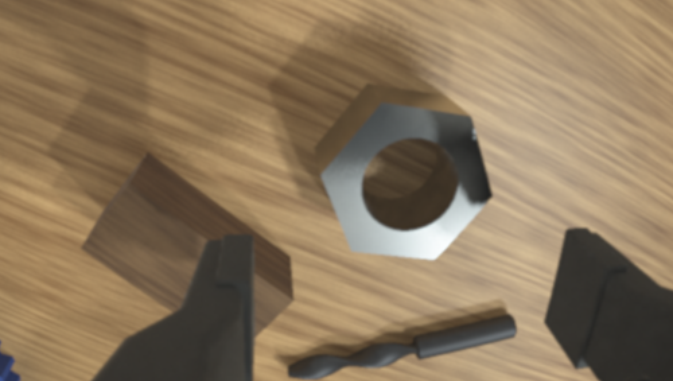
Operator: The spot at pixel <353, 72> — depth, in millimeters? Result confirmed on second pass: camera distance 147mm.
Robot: 147mm
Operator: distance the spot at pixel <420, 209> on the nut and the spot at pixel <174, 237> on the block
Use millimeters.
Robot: 64mm
